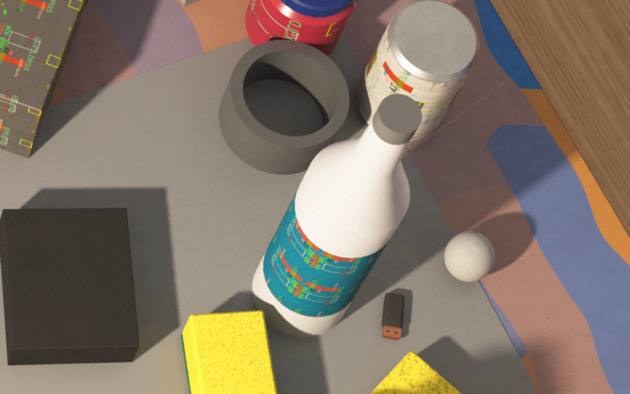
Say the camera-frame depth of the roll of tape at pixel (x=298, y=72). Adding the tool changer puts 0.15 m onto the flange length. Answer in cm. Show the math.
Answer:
Physical size ~ 9.4 cm
Opposite edges: (229, 80), (337, 134)
Size in pixels = sqrt((337 - 229)**2 + (134 - 80)**2) = 121 px
Focal length ~ 2380 px
Distance = focal length * physical size / size in pixels = 2380 * 9.4 / 121 = 184.9 cm
